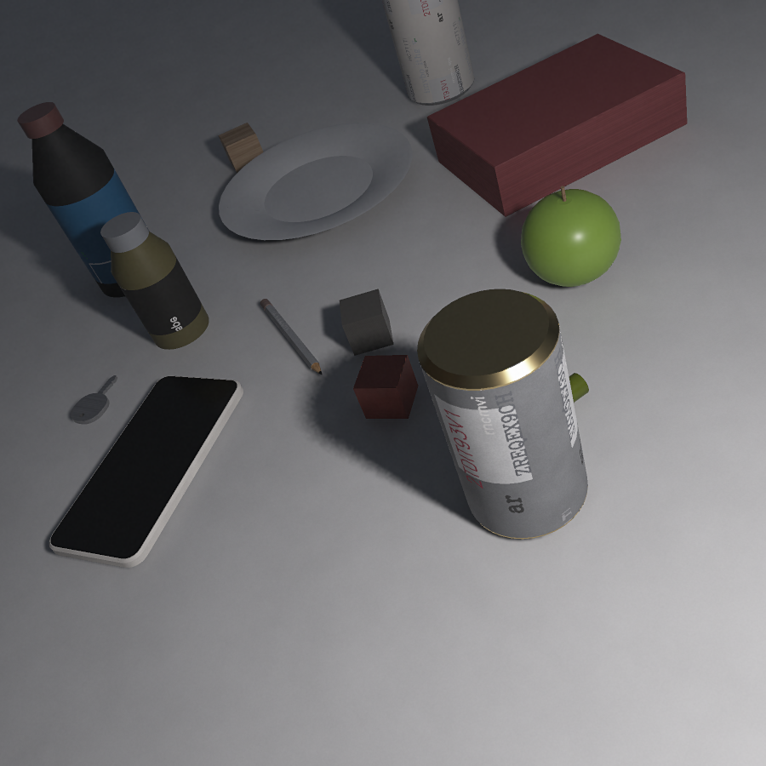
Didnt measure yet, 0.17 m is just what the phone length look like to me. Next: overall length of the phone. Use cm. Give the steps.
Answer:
Distance ≈ 56.1 cm
Edges: (88, 560), (213, 378)
Apparent size = √((213 − 88)² + (560 − 378)²) = 221 px
Focal length ≈ 860 px
Real size = distance × apparent size / focal length = 56.1 × 221 / 860 = 14.4 cm
